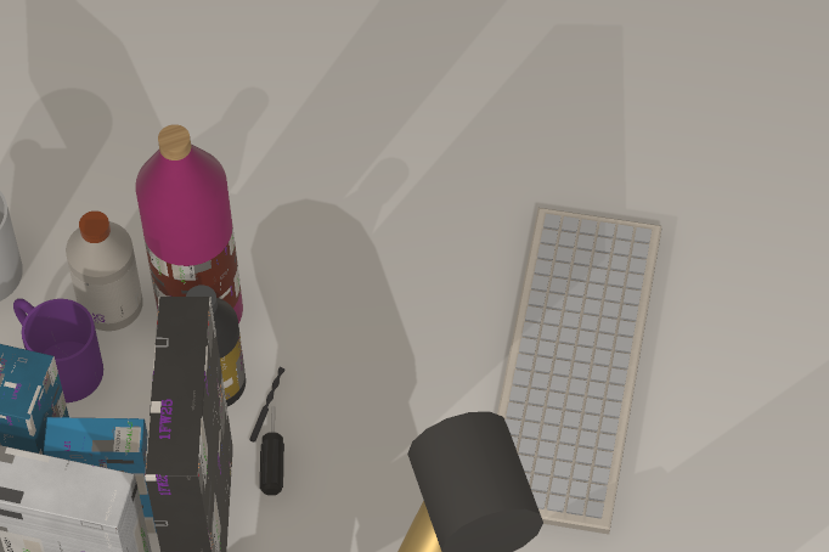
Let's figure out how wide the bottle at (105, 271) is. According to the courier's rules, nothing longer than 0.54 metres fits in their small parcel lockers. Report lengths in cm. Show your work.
Depth ≈ 279.1 cm
Edges: (72, 277), (135, 264)
Size in pixels = √((135 − 72)² + (277 − 264)²) = 64 px
Focal length ≈ 2790 px
Physical size = depth × size in pixels ÷ focal length = 279.1 × 64 ÷ 2790 = 6.4 cm
